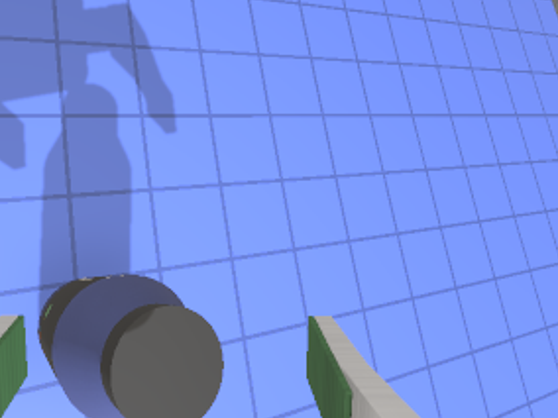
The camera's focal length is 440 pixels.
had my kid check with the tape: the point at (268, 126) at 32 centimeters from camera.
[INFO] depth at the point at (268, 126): 32 centimeters
